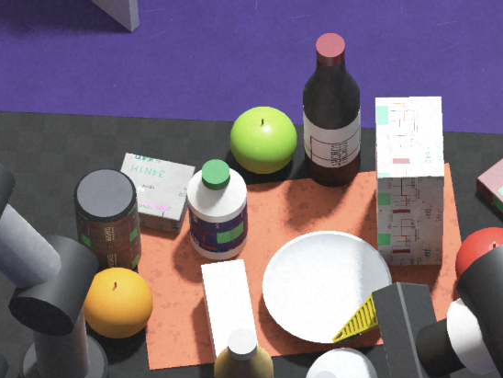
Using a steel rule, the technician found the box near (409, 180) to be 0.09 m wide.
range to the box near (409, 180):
6.31 m.
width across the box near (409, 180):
0.09 m.
